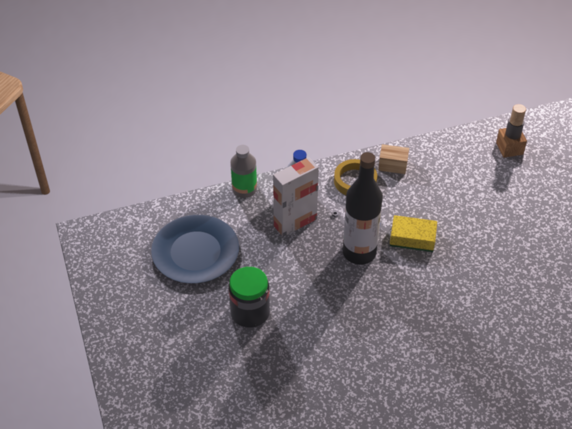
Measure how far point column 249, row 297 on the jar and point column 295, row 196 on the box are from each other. 0.28 metres
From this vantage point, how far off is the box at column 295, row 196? 2.13 metres
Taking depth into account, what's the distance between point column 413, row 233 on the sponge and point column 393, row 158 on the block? 0.22 metres
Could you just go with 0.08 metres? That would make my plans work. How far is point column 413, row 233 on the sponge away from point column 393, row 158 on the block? 0.22 metres
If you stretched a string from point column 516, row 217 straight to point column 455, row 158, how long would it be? 0.22 metres
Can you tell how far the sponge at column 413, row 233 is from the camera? 2.16 metres
